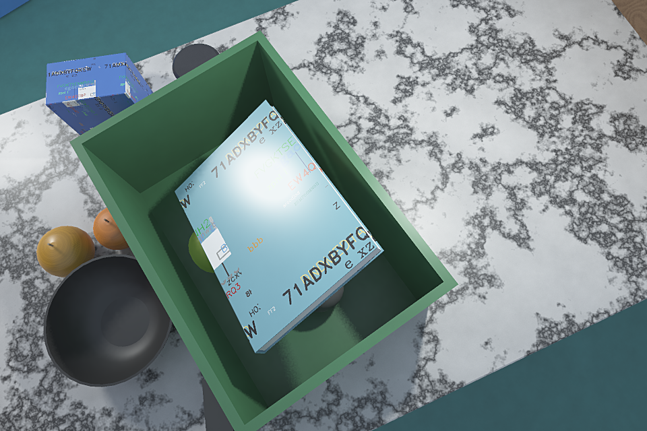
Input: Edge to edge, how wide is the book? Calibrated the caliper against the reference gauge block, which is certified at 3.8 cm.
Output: 16.6 cm.
